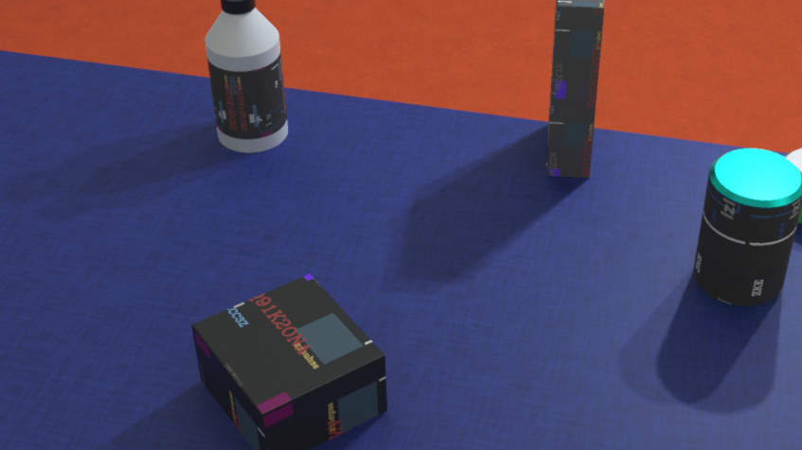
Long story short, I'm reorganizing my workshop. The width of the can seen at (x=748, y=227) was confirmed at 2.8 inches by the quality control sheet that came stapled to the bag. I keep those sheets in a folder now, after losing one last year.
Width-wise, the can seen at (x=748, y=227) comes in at 2.8 inches.
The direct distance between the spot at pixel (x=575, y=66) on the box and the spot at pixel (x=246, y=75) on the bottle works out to 11.5 inches.
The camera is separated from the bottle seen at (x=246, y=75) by 44.8 inches.
